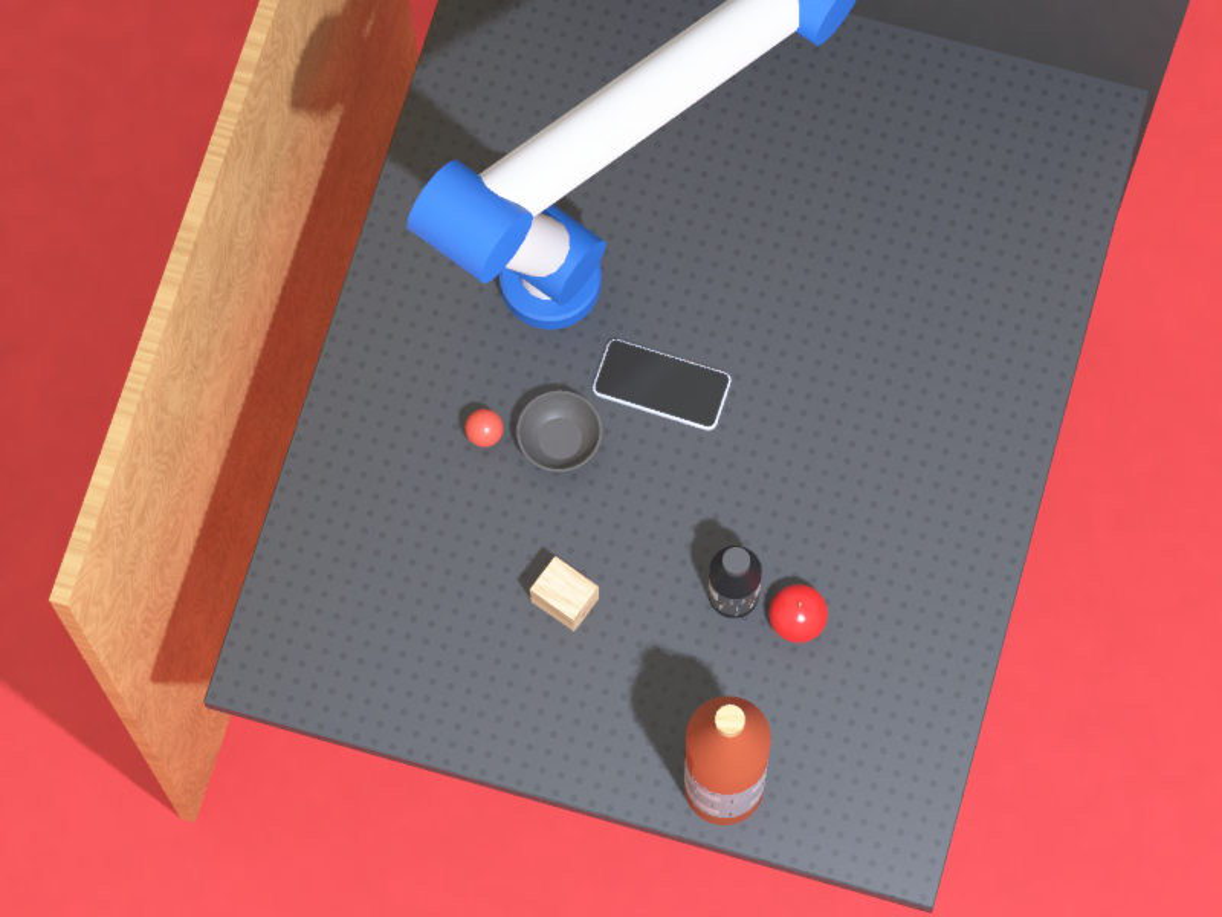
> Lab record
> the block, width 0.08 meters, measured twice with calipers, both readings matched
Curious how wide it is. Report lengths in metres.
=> 0.08 meters.
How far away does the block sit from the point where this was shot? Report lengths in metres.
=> 4.81 meters.
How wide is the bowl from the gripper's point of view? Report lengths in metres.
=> 0.11 meters.
